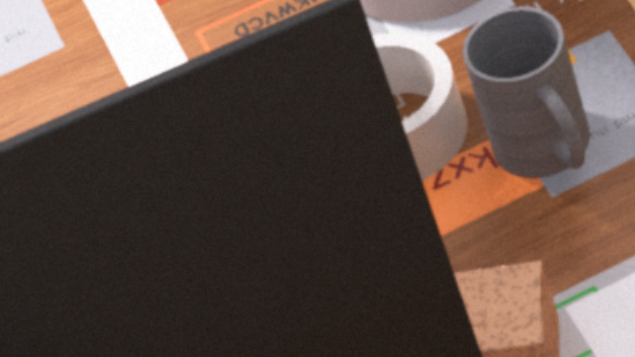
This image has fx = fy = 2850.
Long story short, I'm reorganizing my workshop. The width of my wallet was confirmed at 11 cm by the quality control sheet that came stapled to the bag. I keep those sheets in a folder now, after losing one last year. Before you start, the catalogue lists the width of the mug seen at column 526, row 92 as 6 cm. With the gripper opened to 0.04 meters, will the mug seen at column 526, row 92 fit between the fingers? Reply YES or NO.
NO.
